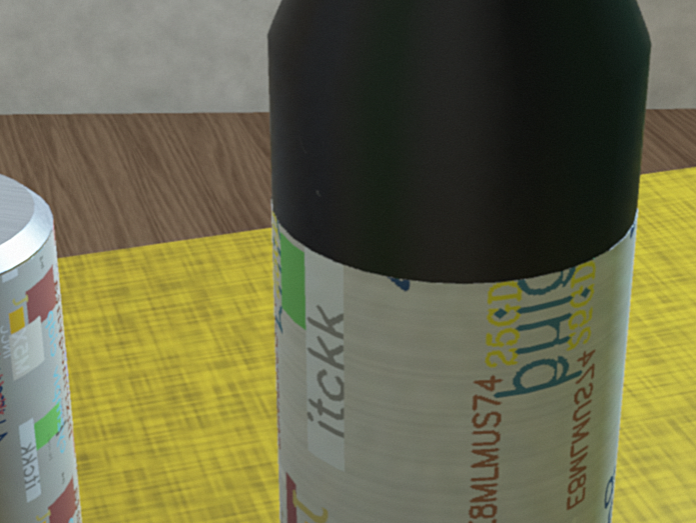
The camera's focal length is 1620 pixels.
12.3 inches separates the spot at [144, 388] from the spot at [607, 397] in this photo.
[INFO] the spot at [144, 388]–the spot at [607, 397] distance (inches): 12.3
